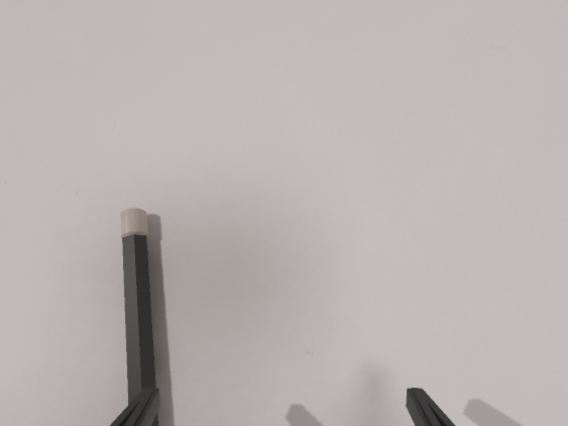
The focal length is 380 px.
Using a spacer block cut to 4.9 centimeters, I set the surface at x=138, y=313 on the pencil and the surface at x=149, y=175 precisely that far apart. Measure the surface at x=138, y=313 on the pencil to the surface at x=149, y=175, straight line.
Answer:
4.9 centimeters
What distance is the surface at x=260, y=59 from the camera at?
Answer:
roughly 13.9 centimeters
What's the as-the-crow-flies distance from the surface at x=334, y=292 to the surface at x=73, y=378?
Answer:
roughly 8.4 centimeters
